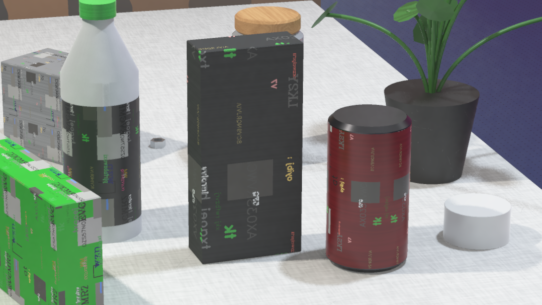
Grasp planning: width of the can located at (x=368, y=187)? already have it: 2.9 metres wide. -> That 2.9 metres doesn't fit this picture. I'd estimate 0.07 metres.
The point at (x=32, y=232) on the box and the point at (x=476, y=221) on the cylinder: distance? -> Looks like 0.37 metres.
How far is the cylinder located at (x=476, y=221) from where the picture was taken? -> I'd estimate 1.43 metres.
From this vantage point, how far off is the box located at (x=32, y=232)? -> About 1.29 metres.
